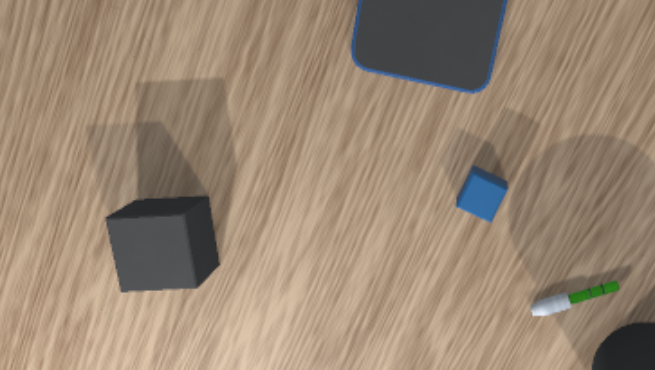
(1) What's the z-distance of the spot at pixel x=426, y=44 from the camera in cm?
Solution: About 41.8 cm.
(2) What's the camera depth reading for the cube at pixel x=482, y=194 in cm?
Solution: About 41.6 cm.
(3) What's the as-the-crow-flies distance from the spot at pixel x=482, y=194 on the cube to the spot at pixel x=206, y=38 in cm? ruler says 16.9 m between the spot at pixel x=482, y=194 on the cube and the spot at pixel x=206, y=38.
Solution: About 16.9 cm, going by the photo. Is 16.9 m a typo?
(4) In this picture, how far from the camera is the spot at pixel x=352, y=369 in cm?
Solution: About 47.6 cm.
